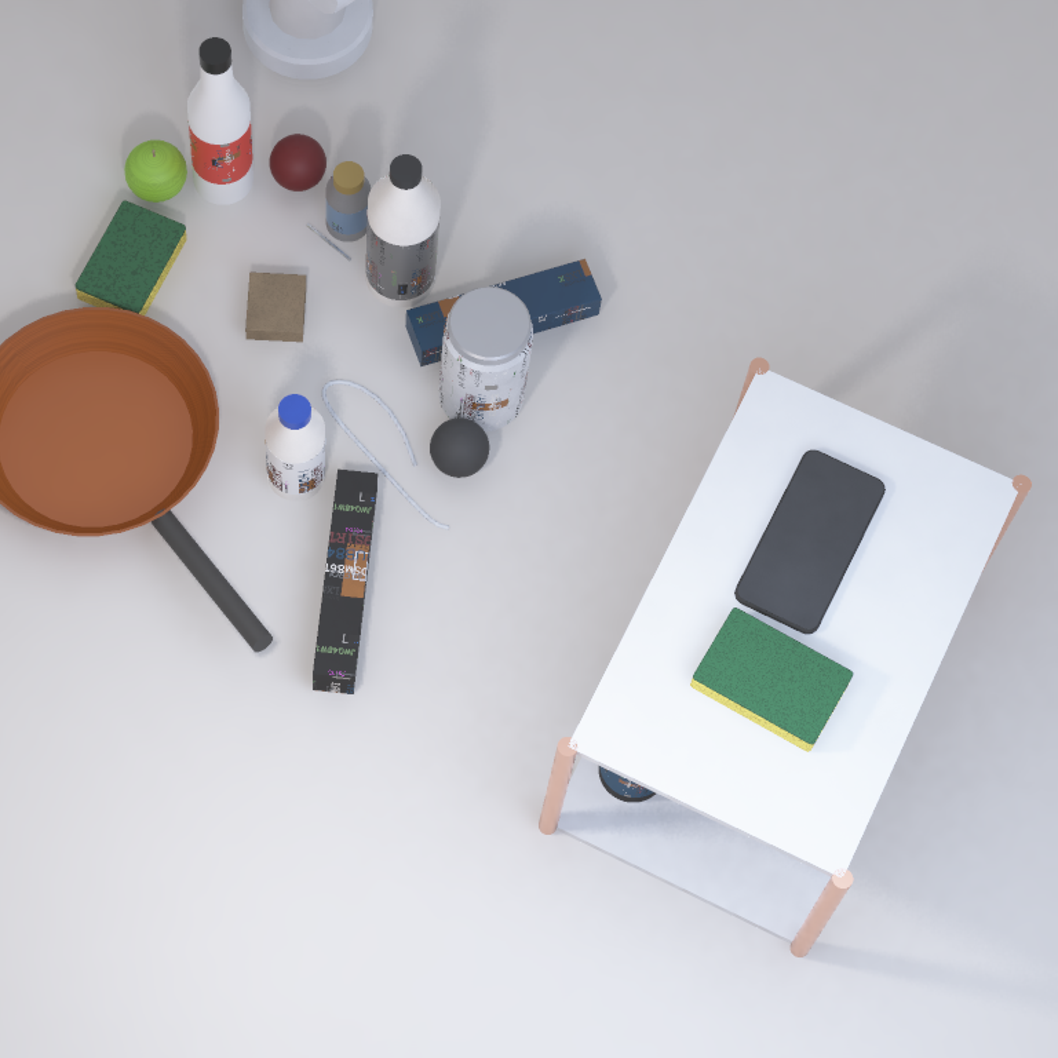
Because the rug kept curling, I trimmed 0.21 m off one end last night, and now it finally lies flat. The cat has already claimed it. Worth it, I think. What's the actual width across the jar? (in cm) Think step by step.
Depth ≈ 253.9 cm
Edge pixels: (443, 354), (528, 362)
Size in the image = √((528 - 443)² + (362 - 354)²) = 85 px
Focal length ≈ 2770 px
Actual size = depth · size in the image / focal length = 253.9 · 85 / 2770 = 7.8 cm
